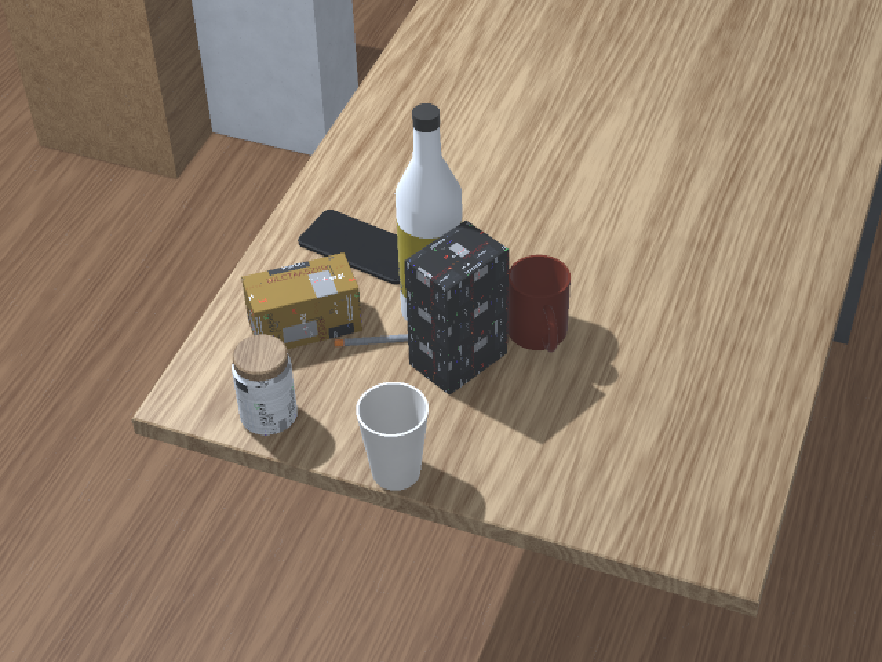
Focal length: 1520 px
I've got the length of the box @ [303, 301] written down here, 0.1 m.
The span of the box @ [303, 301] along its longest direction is 0.1 m.
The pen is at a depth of 1.37 m.
